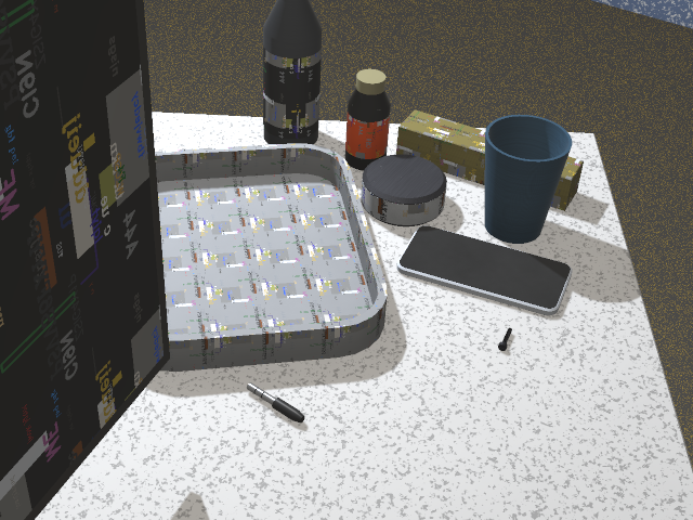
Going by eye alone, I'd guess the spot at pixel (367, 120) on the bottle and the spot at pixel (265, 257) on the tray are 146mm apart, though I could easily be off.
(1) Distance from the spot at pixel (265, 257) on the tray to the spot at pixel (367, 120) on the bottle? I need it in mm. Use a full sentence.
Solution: The vector from the spot at pixel (367, 120) on the bottle to the spot at pixel (265, 257) on the tray has a length of 192mm.
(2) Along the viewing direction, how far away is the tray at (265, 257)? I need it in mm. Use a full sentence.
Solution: Seen from the camera, the tray at (265, 257) lies at a depth of 1044mm.
